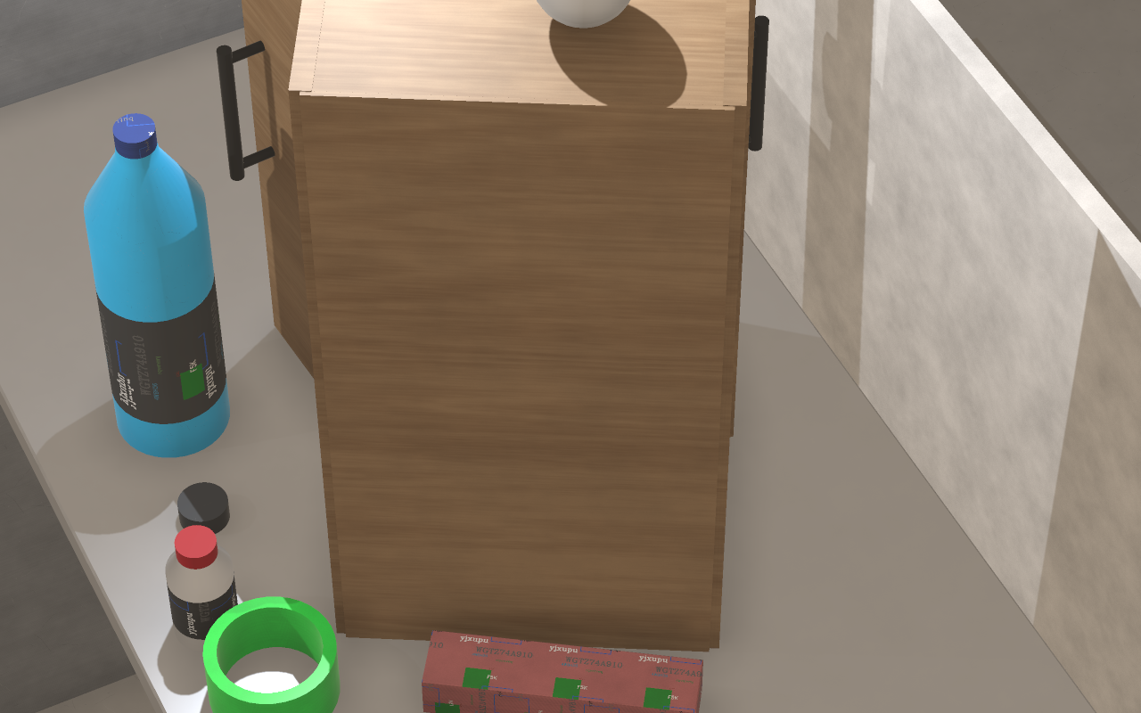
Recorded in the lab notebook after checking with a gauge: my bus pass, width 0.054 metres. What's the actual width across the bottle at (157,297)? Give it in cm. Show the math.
Distance ≈ 249.9 cm
Edges: (96, 294), (214, 276)
Size in pixels = √((214 - 96)² + (294 - 276)²) = 119 px
Focal length ≈ 3400 px
Real size = distance · size in pixels / focal length = 249.9 · 119 / 3400 = 8.7 cm
